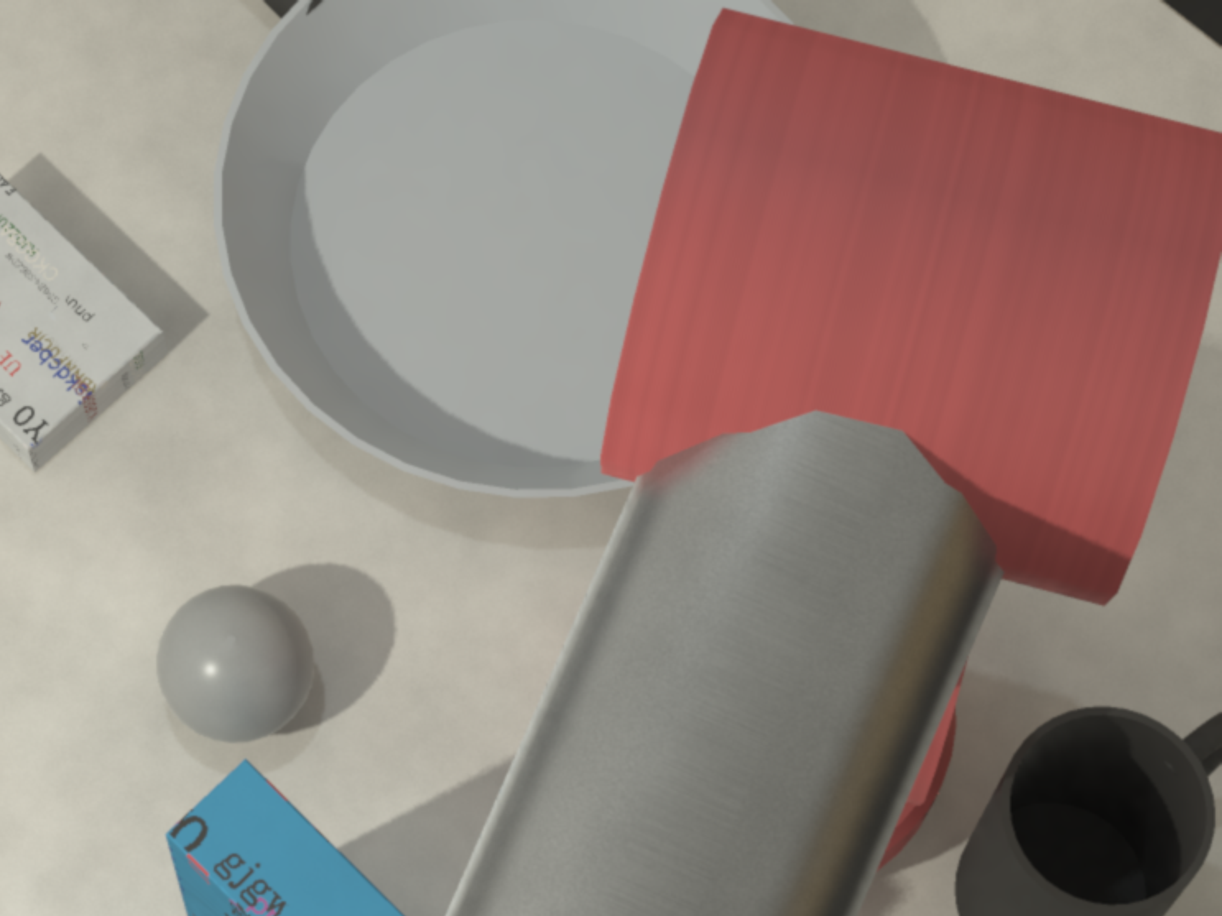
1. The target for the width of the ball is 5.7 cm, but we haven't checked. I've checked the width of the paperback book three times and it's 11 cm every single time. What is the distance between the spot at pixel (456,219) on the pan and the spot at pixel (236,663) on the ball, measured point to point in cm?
21.5 cm
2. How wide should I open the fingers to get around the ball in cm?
5.5 cm
